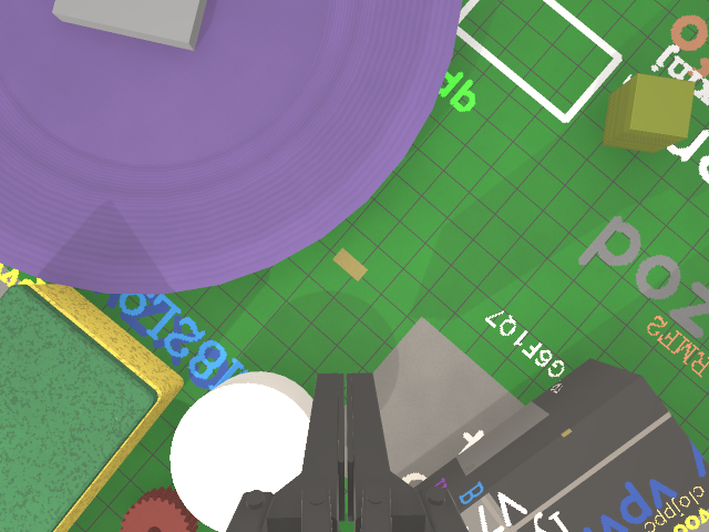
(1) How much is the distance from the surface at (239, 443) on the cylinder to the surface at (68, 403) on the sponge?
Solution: 65mm
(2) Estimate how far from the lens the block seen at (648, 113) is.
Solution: 181mm
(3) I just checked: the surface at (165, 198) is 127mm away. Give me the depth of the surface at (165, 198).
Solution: 127mm
